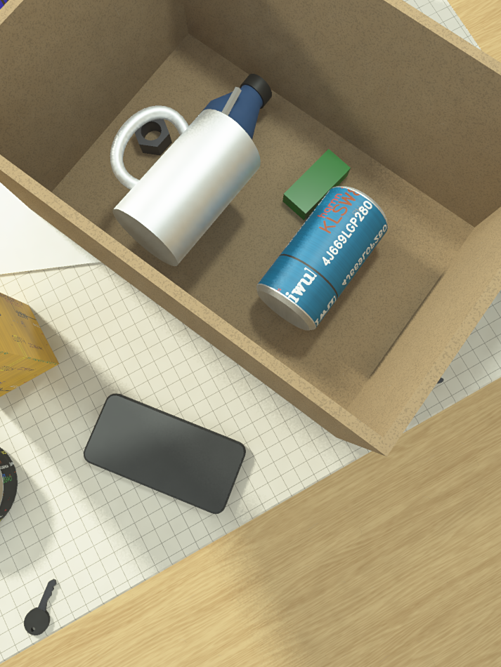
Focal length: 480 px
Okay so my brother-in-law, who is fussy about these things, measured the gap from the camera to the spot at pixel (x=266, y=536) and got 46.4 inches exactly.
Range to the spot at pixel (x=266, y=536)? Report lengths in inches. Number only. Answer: 46.4
